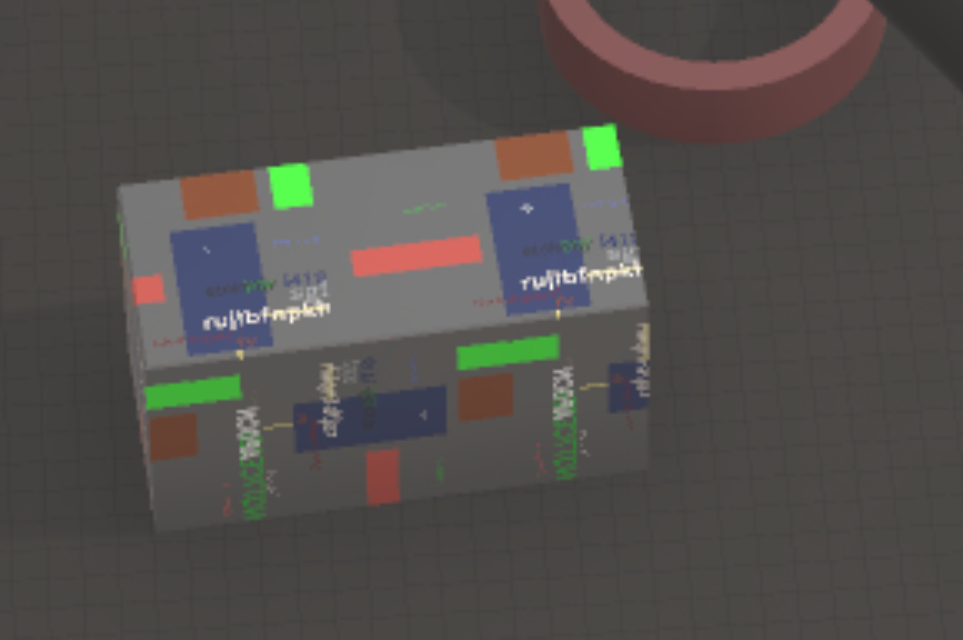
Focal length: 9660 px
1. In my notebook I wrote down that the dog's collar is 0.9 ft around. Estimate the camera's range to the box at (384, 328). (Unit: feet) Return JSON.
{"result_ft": 8}
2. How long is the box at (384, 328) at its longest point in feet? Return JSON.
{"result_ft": 0.4}
